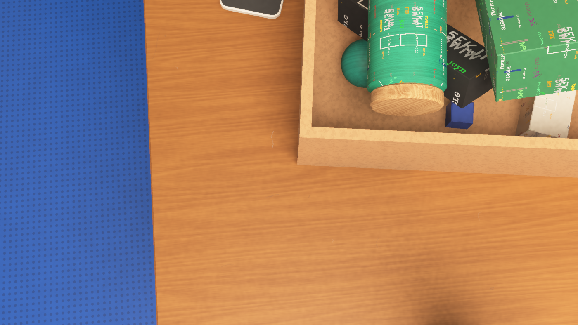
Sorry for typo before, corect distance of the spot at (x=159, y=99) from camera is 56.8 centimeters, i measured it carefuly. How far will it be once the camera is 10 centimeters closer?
46.8 centimeters
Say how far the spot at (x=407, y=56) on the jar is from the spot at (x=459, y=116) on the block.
12.9 centimeters
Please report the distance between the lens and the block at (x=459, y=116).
54.1 centimeters
